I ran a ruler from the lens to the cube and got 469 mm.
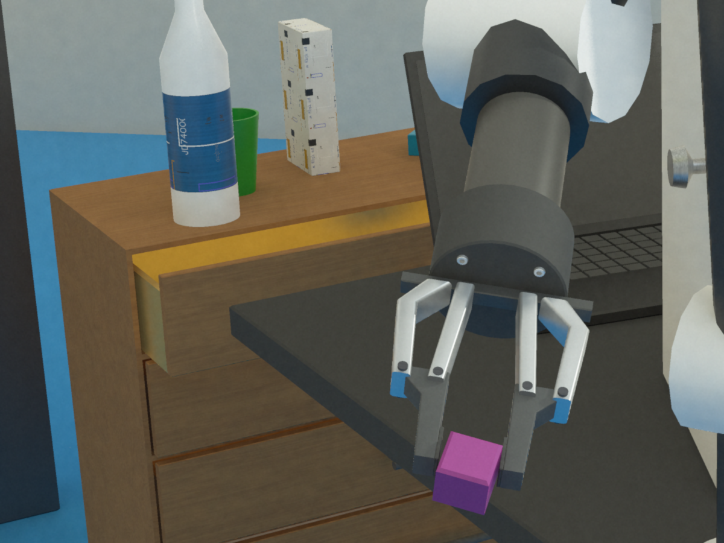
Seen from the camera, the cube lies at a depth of 469 mm.
